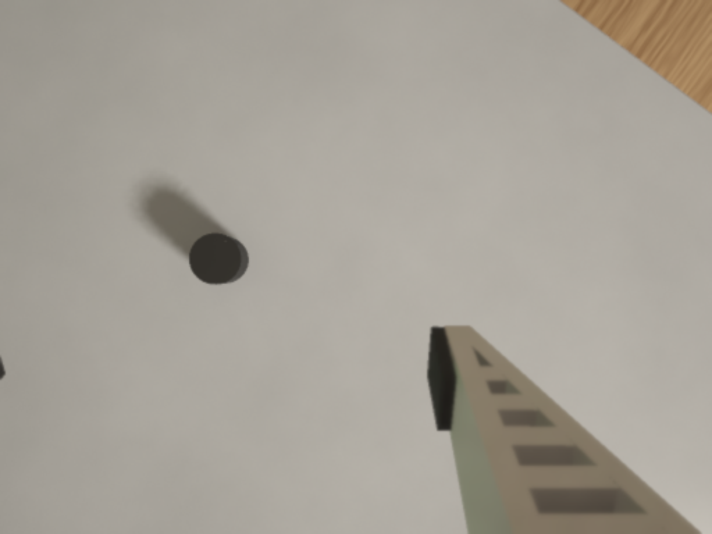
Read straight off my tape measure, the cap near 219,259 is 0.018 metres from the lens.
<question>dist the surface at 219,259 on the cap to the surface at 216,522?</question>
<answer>0.12 metres or so.</answer>
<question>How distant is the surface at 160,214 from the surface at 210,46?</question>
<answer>About 0.079 metres, straight-line.</answer>
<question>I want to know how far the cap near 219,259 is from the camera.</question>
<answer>Roughly 0.245 metres. The 0.018 metres figure must have the wrong number or unit.</answer>
